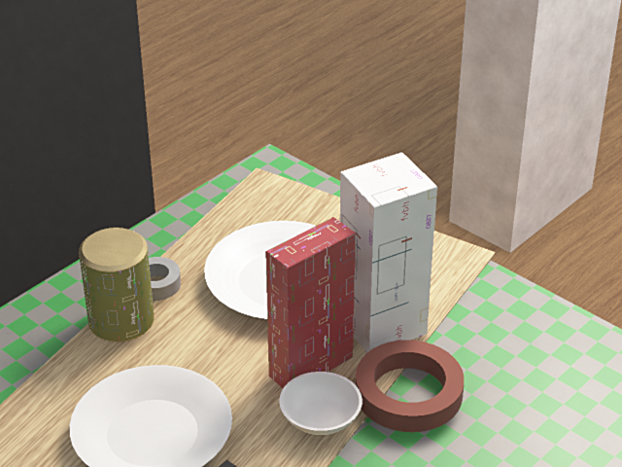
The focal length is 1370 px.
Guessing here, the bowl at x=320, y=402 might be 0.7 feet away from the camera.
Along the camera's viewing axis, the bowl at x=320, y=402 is 4.7 feet out.
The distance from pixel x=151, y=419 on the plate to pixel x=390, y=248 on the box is 1 foot.
